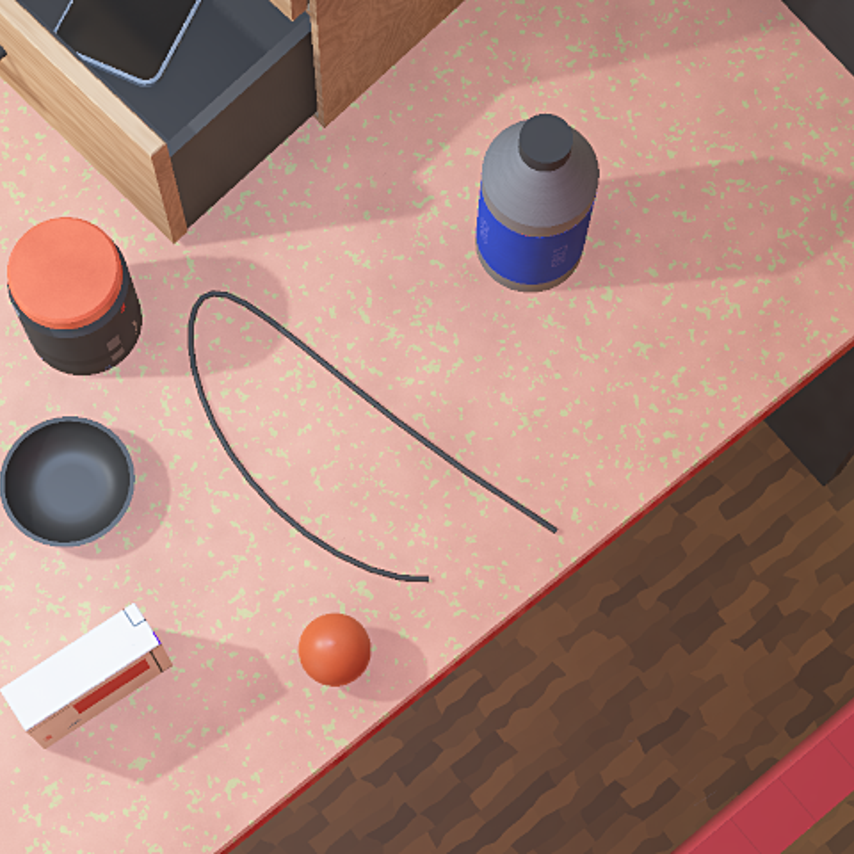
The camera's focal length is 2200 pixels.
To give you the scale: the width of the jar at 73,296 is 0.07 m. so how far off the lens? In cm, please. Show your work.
Actual span: about 7.0 cm (given)
Opposite edges: (21, 322), (127, 269)
Span in the image = sqrt((127 - 21)^2 + (322 - 269)^2) = 119 px
Distance from the camera = focal length * actual span / span in the image = 2200 * 7.0 / 119 = 129.4 cm
